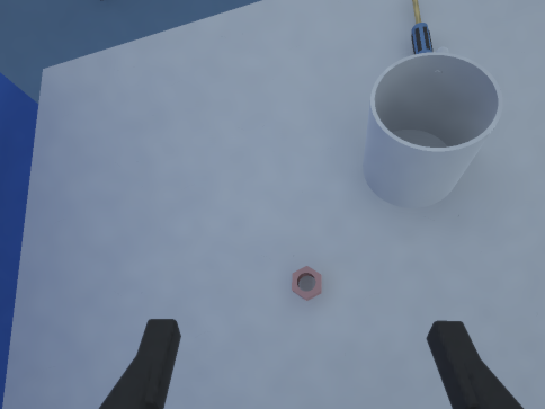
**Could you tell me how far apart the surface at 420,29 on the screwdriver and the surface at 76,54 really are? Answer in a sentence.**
A straight line from the surface at 420,29 on the screwdriver to the surface at 76,54 would be 2167 mm long.

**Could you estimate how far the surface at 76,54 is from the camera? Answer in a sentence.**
The depth of the surface at 76,54 is 1991 mm.

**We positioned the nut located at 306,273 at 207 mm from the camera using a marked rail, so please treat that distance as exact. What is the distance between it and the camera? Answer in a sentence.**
The camera sees the nut located at 306,273 at a depth of 207 mm.

